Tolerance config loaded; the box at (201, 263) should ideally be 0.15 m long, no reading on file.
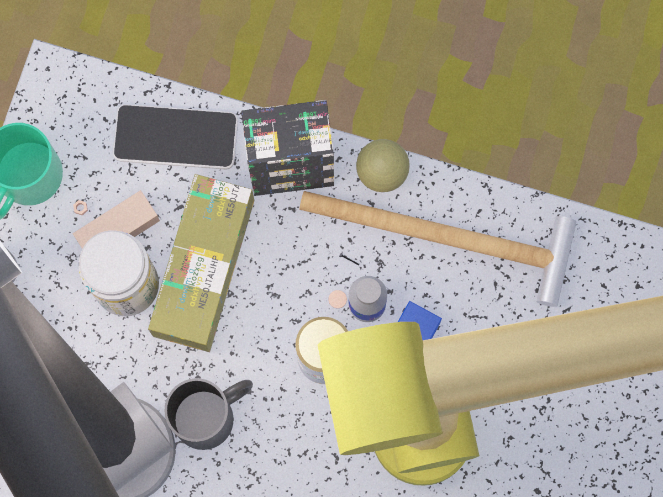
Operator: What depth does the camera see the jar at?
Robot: Around 2.08 m
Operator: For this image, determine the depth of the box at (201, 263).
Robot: Around 2.17 m
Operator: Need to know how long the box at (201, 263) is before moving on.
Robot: Around 0.21 m
